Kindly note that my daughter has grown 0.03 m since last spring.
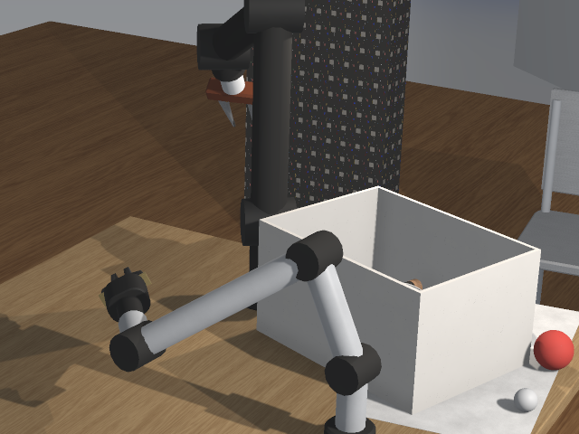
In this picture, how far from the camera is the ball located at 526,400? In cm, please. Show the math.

True span ≈ 3.8 cm
Endpoints: (514, 400), (537, 400)
Span in pixels = 537 − 514 = 23 px
Focal length ≈ 1330 px
Depth = focal length × true span / span in pixels = 1330 × 3.8 / 23 = 219.7 cm
